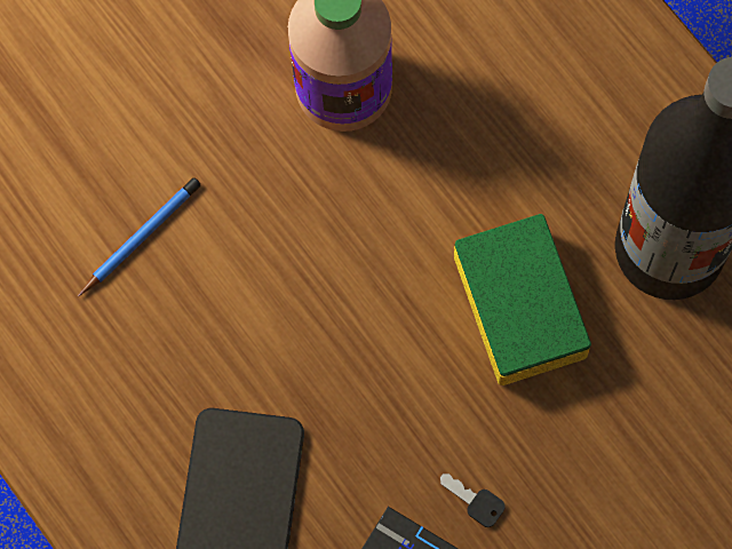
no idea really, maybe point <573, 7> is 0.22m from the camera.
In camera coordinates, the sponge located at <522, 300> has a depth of 1.42m.
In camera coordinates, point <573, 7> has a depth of 1.52m.
